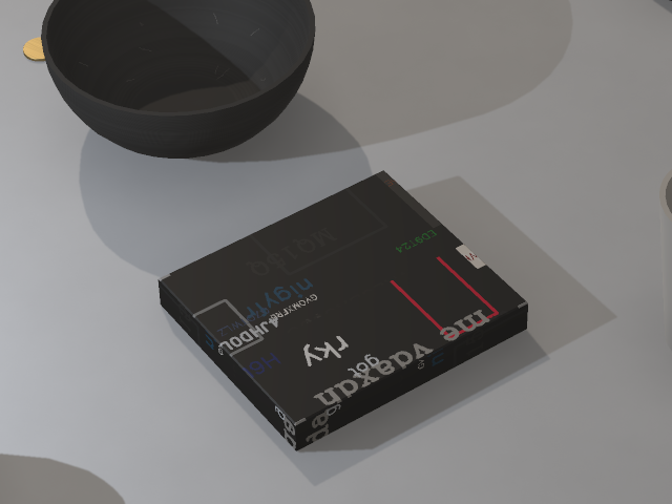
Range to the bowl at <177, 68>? Approximately 1.407 m
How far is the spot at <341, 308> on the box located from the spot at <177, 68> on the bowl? Approximately 0.237 m
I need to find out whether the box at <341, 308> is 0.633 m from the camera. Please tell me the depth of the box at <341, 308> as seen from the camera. Approximately 1.24 m
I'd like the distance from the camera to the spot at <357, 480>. Approximately 1.182 m
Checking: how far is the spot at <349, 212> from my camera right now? Approximately 1.293 m
